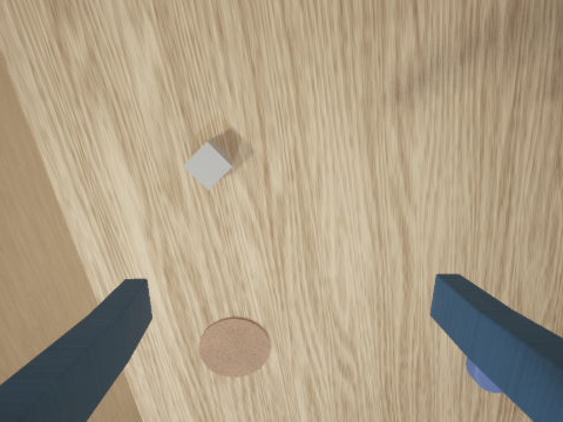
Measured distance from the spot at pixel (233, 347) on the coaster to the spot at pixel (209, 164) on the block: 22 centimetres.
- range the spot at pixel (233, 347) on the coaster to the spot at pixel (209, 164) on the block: 22 centimetres
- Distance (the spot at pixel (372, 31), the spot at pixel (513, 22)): 12 centimetres
